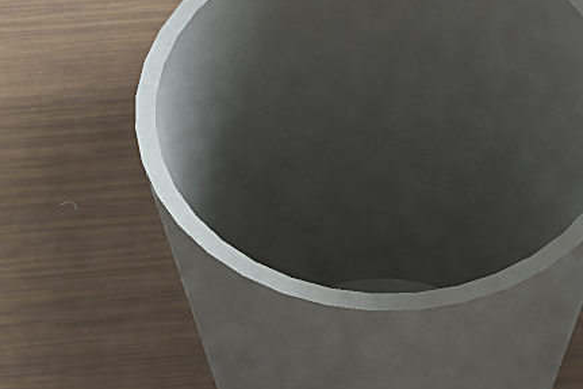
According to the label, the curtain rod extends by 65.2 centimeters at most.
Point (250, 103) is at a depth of 48.4 centimeters.
